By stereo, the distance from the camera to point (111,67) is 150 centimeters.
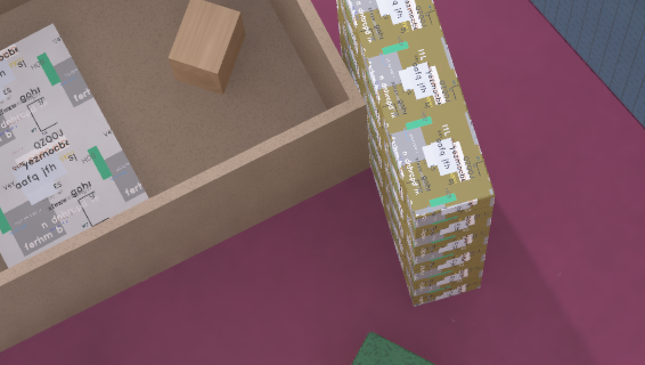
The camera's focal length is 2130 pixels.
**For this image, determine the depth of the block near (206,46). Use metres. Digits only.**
1.45

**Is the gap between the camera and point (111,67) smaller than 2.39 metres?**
yes

